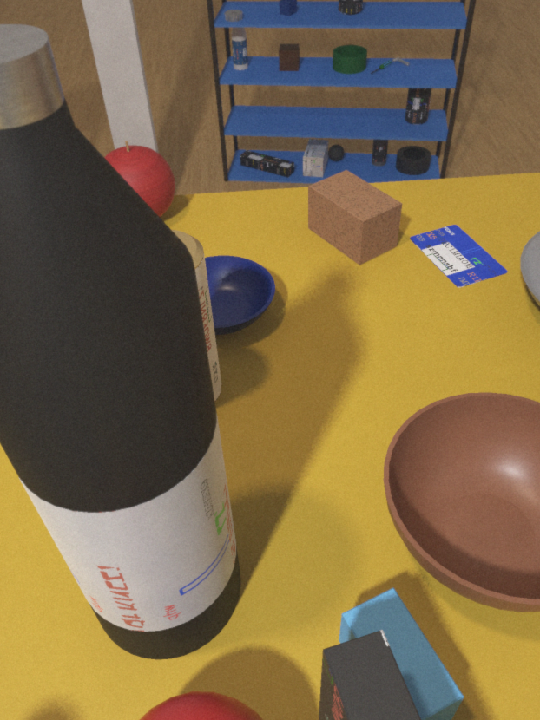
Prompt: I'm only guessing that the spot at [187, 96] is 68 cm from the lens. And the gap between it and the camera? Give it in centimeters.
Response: 269.8 cm

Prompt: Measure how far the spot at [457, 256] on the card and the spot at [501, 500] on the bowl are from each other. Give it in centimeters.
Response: 27.1 cm

